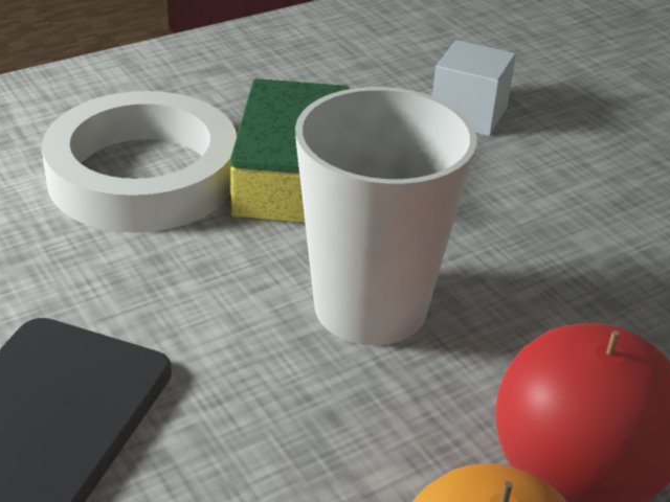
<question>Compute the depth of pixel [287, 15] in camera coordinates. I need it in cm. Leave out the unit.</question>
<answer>76.2</answer>
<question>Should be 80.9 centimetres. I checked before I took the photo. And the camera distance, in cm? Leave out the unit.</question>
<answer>80.9</answer>
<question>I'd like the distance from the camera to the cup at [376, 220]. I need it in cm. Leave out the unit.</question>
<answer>46.7</answer>
